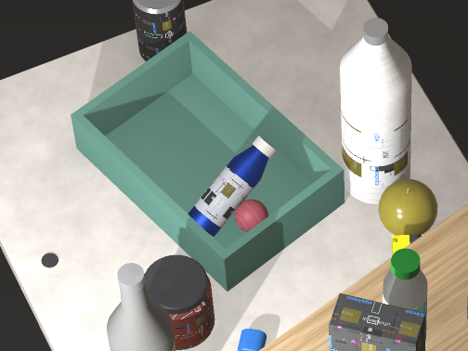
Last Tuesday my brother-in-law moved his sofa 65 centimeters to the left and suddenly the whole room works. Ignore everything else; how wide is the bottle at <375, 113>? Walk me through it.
Depth ≈ 309.3 cm
Endpoints: (341, 110), (410, 110)
Span in pixels = 410 − 341 = 69 px
Focal length ≈ 2500 px
True span = depth × span in pixels ÷ focal length = 309.3 × 69 ÷ 2500 = 8.5 cm
